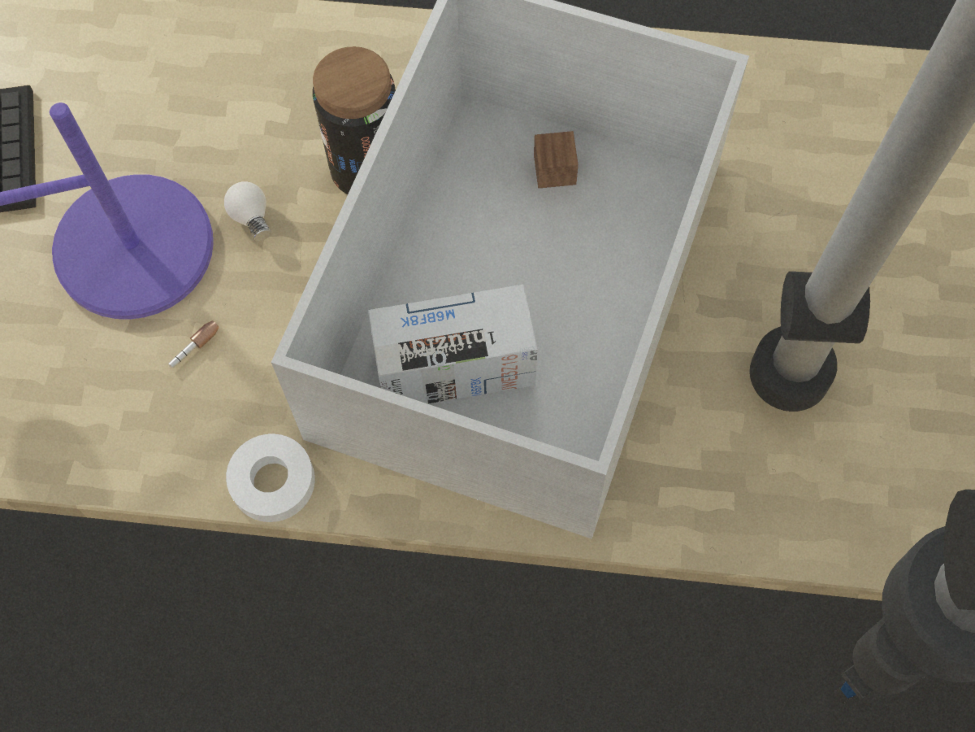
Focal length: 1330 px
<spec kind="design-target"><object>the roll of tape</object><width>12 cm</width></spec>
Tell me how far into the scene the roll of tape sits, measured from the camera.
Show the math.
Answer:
True span ≈ 7.0 cm
Edges: (234, 499), (307, 455)
Apparent span = √((307 - 234)² + (499 - 455)²) = 85 px
Depth = focal length × true span / apparent span = 1330 × 7.0 / 85 = 109.5 cm
